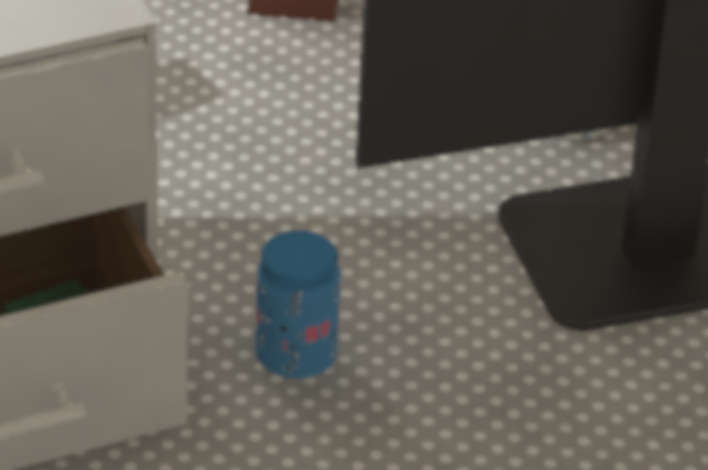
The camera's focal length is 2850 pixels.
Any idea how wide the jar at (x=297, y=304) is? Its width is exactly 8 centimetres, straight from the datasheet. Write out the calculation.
Actual span ≈ 8.0 cm (given)
So the width is 8.0 cm.
